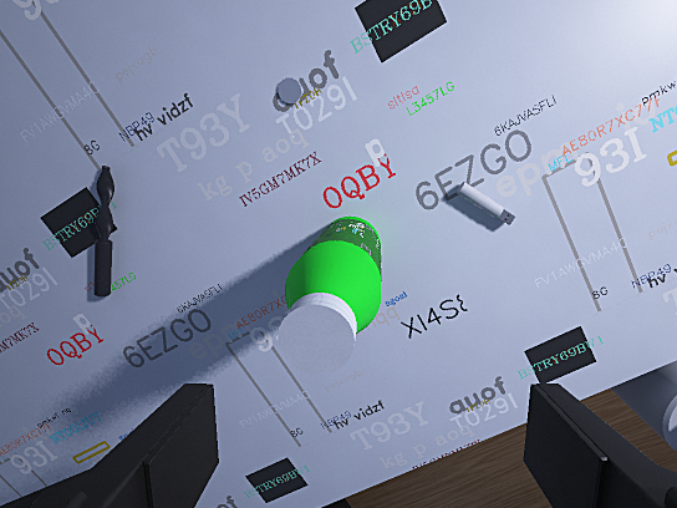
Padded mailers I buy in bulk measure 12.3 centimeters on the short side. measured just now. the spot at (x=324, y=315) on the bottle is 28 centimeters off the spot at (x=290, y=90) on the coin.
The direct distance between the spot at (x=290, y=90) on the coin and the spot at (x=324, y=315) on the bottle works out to 28 centimeters.
